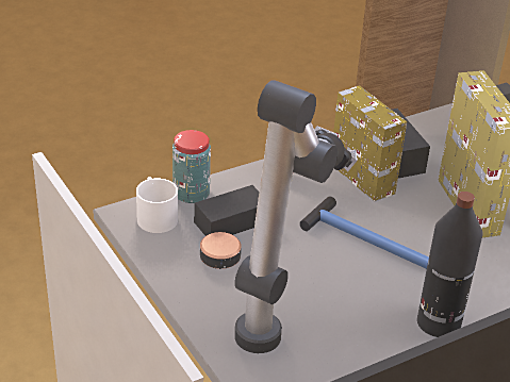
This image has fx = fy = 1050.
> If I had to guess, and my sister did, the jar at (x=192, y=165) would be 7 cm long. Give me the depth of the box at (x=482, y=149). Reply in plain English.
The box at (x=482, y=149) sits 219 cm from the camera.
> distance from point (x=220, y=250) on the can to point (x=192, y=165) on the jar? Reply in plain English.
The direct distance between point (x=220, y=250) on the can and point (x=192, y=165) on the jar works out to 22 cm.
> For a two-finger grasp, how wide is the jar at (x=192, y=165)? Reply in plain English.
The physical width of the jar at (x=192, y=165) comes out to 8 cm.
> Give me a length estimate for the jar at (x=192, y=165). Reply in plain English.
The longest visible dimension of the jar at (x=192, y=165) is 16 cm.
